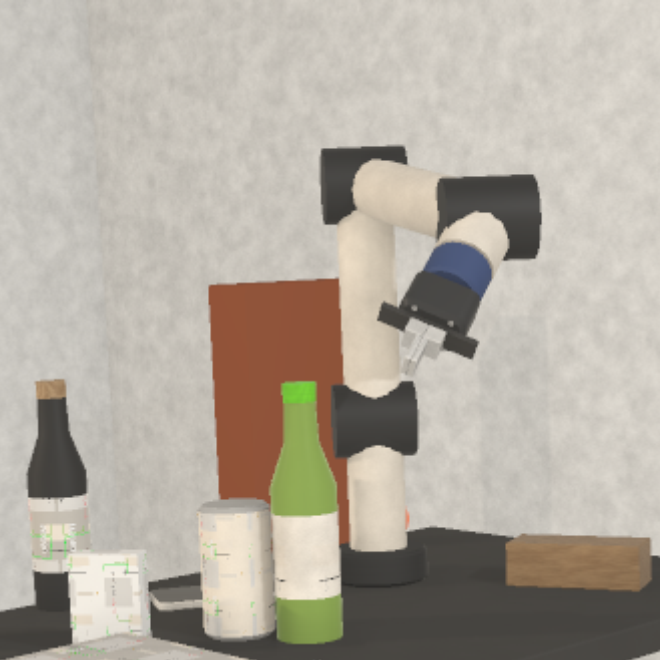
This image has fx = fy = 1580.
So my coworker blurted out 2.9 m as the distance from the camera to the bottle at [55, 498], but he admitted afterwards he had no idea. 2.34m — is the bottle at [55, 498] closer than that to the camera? yes
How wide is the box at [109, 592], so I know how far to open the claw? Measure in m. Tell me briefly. Approximately 0.07m.
